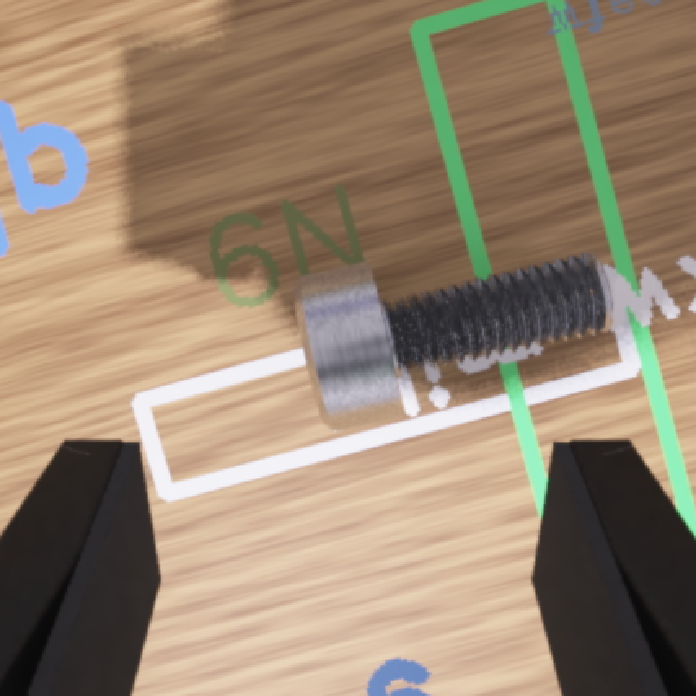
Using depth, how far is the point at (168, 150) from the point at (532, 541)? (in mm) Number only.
112
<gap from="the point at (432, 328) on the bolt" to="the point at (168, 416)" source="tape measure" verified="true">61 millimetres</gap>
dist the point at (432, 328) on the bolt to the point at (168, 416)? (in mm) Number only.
61
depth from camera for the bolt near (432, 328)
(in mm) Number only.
153
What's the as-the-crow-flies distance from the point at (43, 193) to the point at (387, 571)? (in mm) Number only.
108
